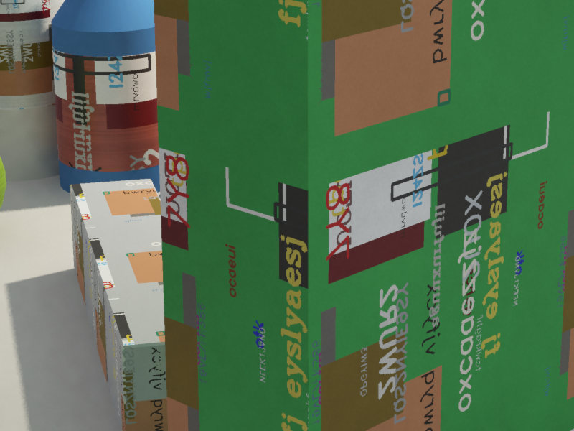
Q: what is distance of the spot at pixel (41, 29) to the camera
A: 83.9 cm
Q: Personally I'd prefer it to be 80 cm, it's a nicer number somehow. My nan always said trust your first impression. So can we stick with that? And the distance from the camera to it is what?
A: 83.9 cm
